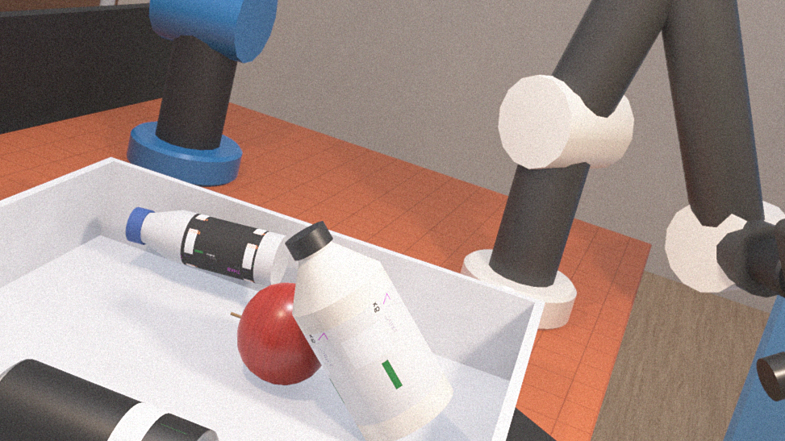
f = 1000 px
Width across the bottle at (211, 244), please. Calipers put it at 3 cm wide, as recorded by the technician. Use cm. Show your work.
Actual size: about 3.0 cm (as stated)
Answer: 3.0 cm
